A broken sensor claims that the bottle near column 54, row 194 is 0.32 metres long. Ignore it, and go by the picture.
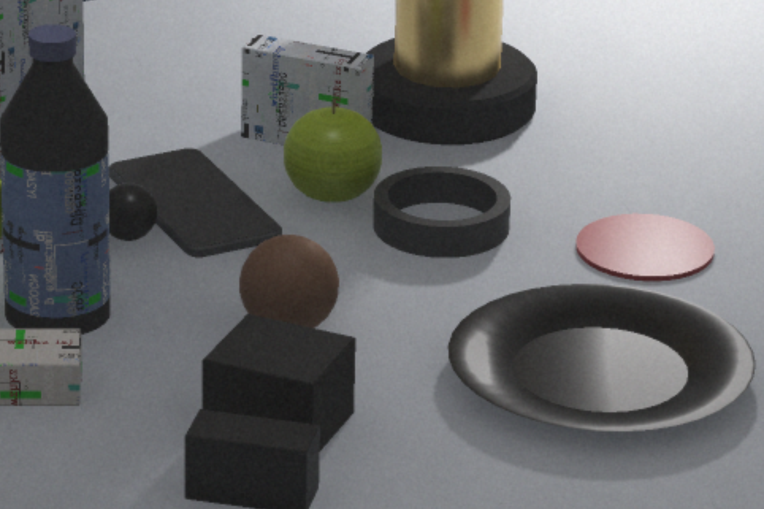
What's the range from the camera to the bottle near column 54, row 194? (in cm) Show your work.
Physical size ≈ 20.3 cm
Edges: (53, 24), (56, 328)
Apparent size = √((56 − 53)² + (328 − 24)²) = 304 px
Focal length ≈ 3570 px
Distance = focal length × physical size / apparent size = 3570 × 20.3 / 304 = 238.4 cm
